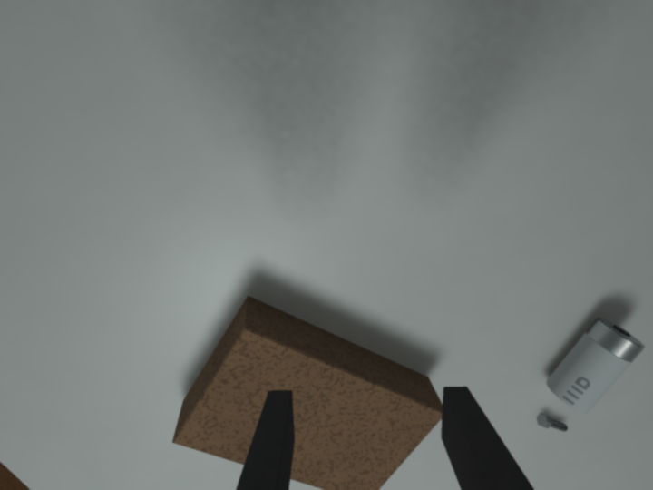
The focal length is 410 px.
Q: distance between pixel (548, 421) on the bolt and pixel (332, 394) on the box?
156 millimeters or so.
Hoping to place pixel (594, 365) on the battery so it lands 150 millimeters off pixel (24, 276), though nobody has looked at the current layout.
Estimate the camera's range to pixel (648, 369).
Depth: 266 millimeters.
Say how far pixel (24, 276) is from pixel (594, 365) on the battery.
That's roughly 295 millimeters.
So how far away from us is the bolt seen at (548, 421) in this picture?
The depth is 263 millimeters.
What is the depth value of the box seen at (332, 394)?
203 millimeters, roughly.
